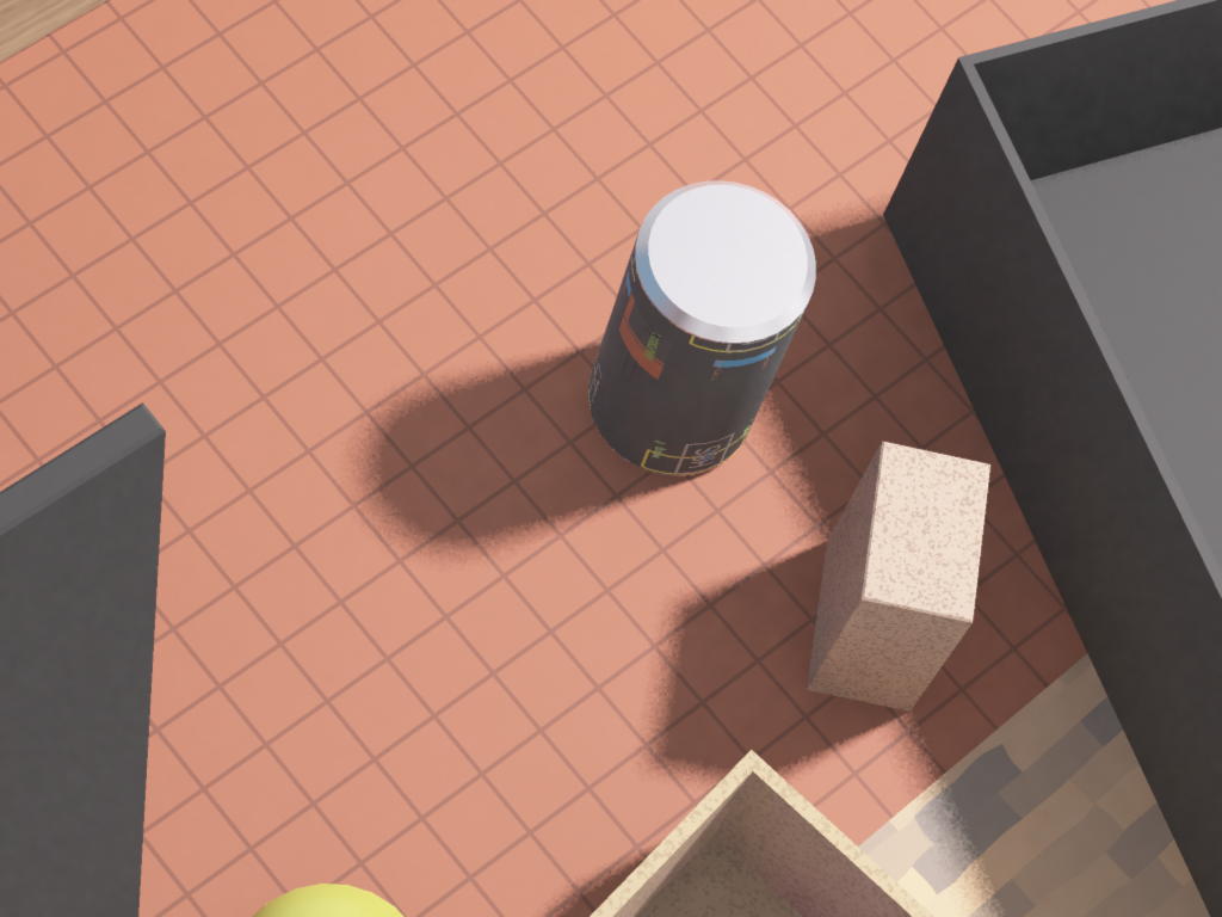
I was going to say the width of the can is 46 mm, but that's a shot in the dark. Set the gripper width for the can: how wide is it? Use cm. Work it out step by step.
Distance from the camera ≈ 110.2 cm
Edges: (618, 294), (779, 363)
Size in pixels = √((779 − 618)² + (363 − 294)²) = 175 px
Focal length ≈ 3030 px
True size = distance from the camera × size in pixels ÷ focal length = 110.2 × 175 ÷ 3030 = 6.4 cm
